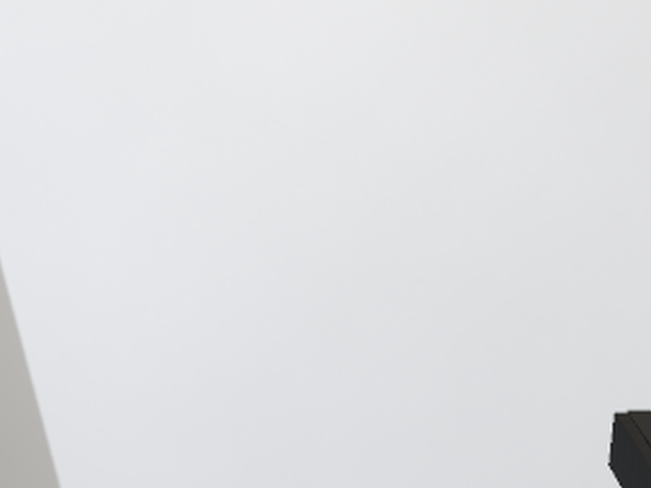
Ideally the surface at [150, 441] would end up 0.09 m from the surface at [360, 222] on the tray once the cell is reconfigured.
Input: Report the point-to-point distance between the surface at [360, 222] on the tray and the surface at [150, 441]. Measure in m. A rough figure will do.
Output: 0.07 m
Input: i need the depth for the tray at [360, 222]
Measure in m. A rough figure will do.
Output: 0.25 m
